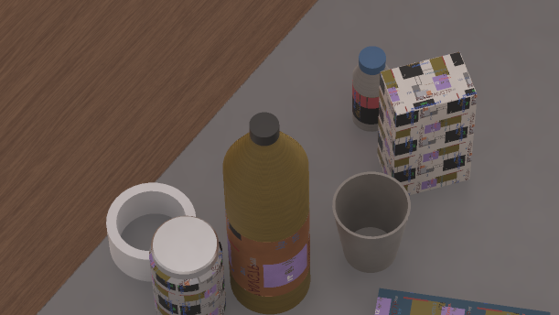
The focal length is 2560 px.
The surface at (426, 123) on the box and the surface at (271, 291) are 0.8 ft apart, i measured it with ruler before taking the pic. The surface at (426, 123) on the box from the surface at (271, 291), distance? 0.8 ft
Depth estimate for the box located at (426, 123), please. About 8.9 ft
